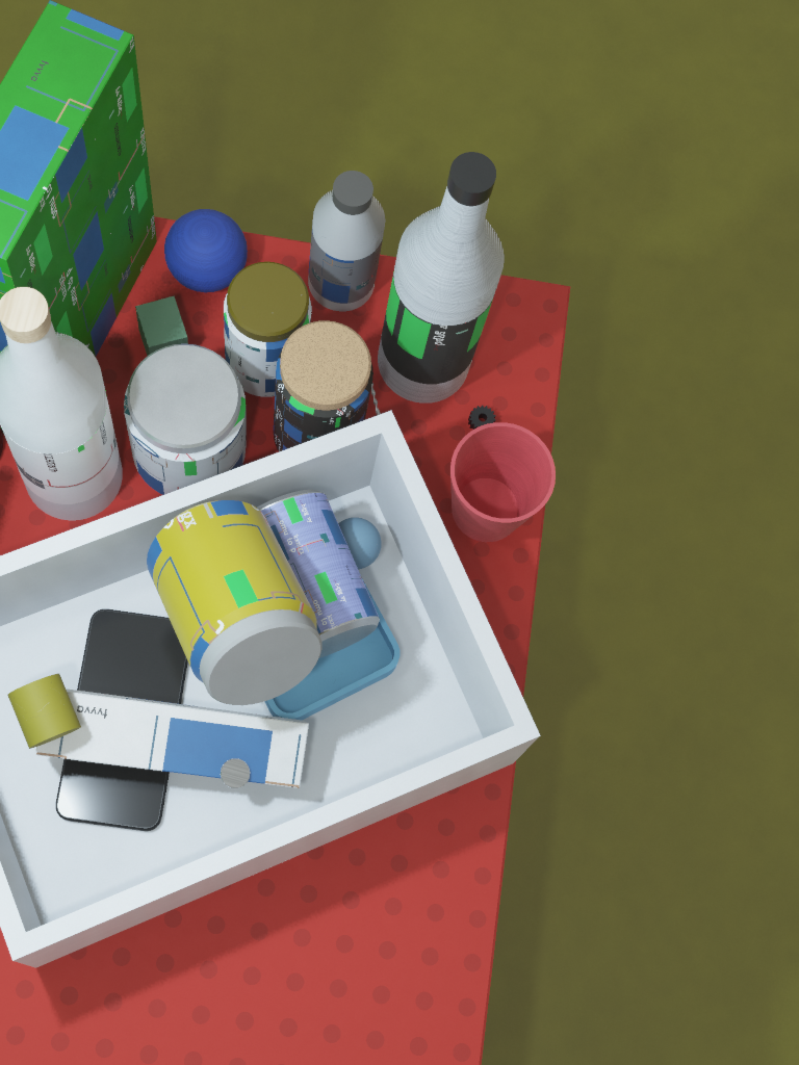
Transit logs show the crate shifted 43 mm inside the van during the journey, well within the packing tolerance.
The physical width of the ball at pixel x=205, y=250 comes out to 65 mm.
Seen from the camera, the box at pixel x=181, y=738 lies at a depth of 1135 mm.
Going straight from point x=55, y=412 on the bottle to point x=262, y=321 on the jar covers 193 mm.
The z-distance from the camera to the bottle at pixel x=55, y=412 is 1050 mm.
